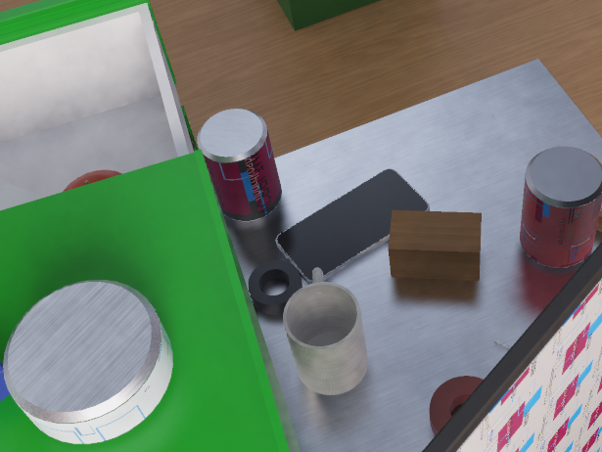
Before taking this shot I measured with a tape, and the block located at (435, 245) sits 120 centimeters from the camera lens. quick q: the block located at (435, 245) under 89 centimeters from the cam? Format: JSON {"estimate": false}
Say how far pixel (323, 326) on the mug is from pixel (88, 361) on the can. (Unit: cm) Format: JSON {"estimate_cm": 60.2}
